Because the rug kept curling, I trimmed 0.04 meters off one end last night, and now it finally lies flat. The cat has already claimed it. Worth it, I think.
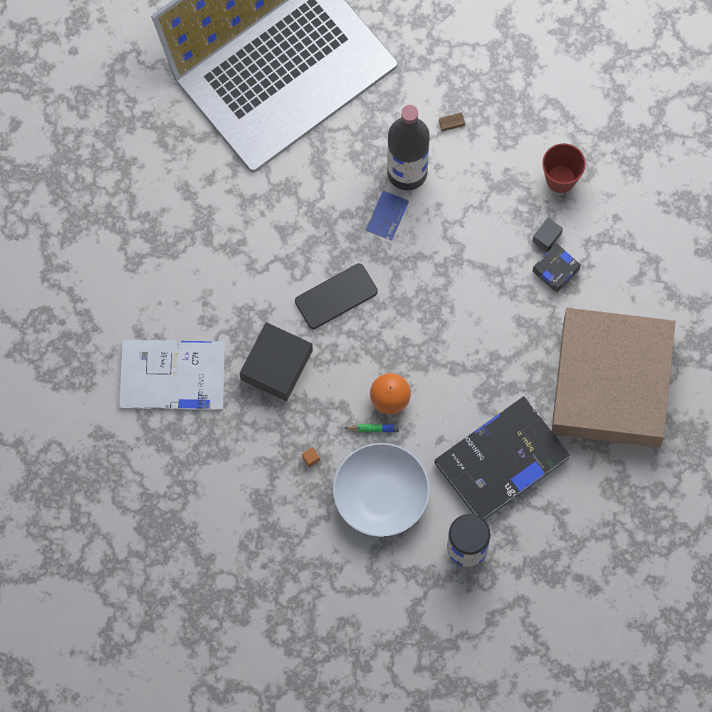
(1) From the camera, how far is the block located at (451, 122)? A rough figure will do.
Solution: 5.2 meters
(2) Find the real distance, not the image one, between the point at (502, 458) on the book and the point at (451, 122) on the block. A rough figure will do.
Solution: 0.7 meters
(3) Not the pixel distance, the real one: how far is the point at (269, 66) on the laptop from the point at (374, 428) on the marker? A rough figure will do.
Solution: 0.7 meters
